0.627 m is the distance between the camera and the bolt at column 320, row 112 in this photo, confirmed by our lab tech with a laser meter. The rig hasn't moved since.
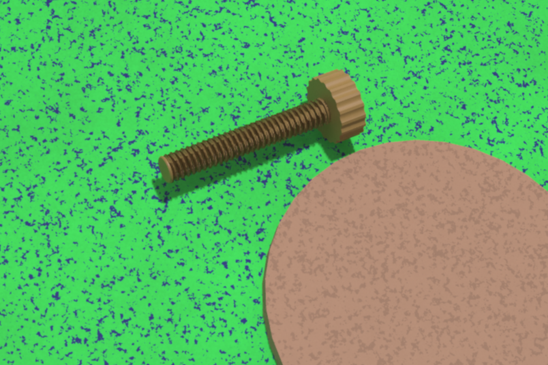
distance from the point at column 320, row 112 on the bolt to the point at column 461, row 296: 0.076 m.
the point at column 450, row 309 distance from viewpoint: 0.619 m.
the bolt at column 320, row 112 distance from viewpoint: 0.627 m.
